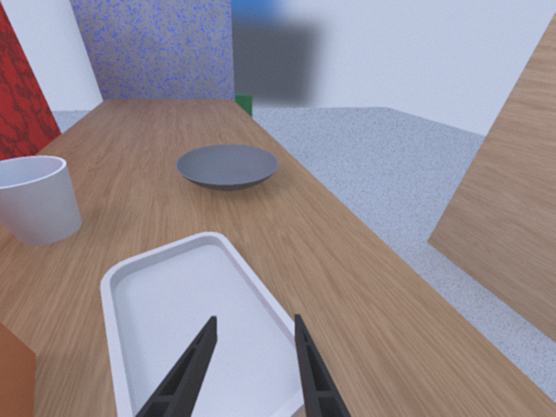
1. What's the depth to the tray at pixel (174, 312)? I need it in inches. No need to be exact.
9 inches
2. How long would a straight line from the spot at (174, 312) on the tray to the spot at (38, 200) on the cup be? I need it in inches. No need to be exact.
8 inches
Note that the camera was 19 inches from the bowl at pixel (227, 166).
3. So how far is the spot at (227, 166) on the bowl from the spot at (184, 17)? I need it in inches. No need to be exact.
34 inches
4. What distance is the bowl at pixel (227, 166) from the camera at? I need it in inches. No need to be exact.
19 inches
